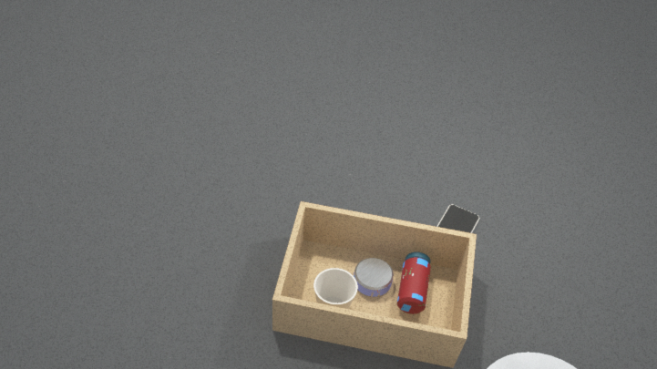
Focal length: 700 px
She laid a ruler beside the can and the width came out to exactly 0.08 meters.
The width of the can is 0.08 meters.
